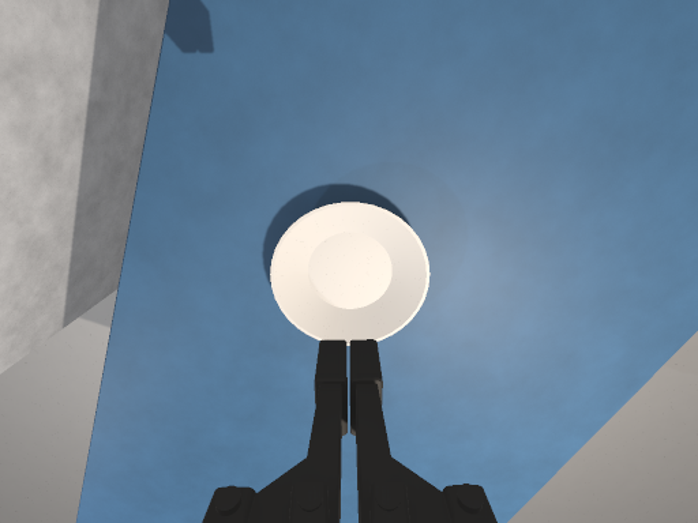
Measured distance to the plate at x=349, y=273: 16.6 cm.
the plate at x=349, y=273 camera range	16.6 cm
